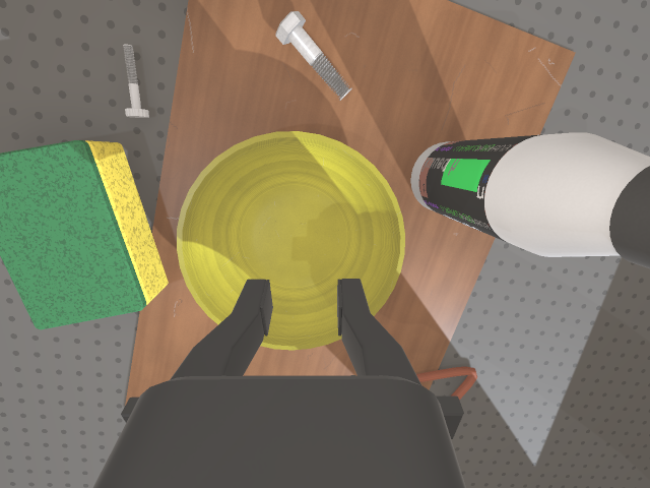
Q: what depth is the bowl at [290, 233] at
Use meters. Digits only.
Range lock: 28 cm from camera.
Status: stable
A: 0.28
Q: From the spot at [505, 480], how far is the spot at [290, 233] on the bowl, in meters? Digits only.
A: 0.415
